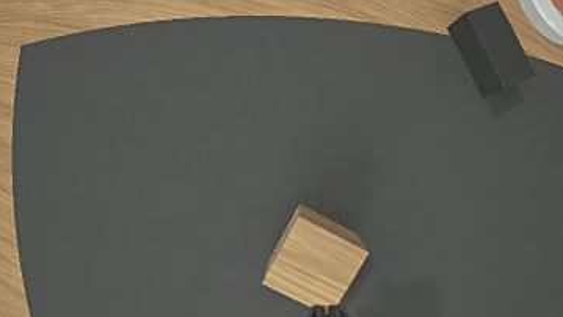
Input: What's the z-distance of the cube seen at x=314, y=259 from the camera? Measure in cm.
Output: 19.8 centimeters
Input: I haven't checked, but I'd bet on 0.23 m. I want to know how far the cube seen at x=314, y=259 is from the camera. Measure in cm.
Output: 19.8 centimeters
